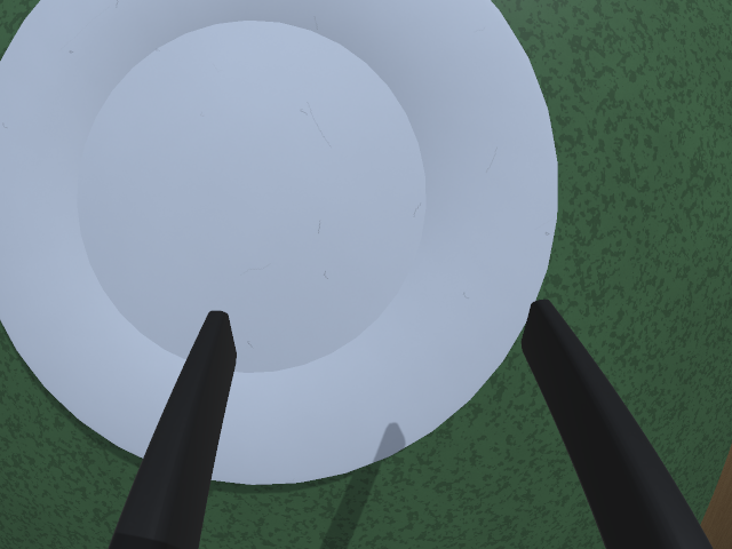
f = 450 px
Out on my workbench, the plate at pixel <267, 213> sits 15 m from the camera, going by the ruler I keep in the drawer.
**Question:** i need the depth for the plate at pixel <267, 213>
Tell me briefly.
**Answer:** That 15 m doesn't fit this picture. I'd estimate 15.4 centimeters.

